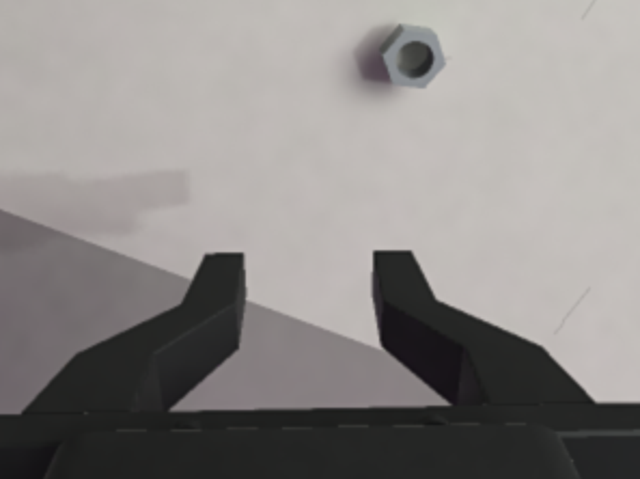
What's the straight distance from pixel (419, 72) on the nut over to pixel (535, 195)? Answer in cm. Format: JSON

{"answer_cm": 6.2}

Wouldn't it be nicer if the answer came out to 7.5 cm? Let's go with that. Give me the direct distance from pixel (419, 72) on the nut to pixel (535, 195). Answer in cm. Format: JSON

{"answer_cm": 6.2}

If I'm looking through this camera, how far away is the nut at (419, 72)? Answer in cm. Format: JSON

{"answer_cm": 17.3}

